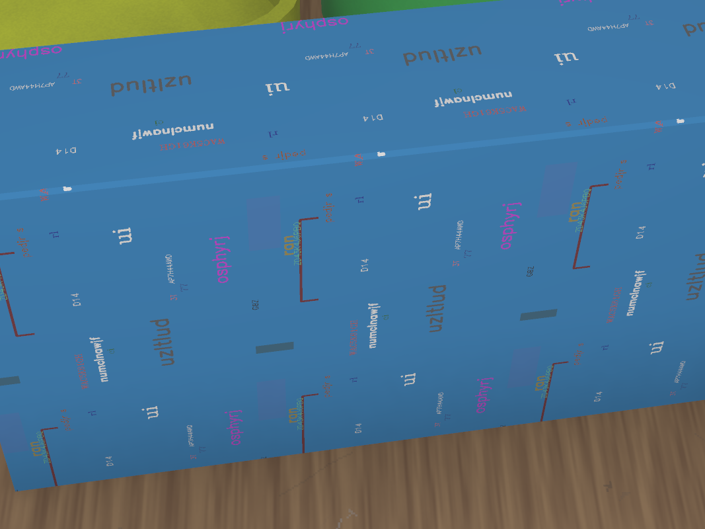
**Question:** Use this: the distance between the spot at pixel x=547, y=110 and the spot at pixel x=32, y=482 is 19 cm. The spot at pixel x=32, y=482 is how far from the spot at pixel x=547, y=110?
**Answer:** 19 cm

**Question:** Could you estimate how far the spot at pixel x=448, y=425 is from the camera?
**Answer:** 42.9 cm

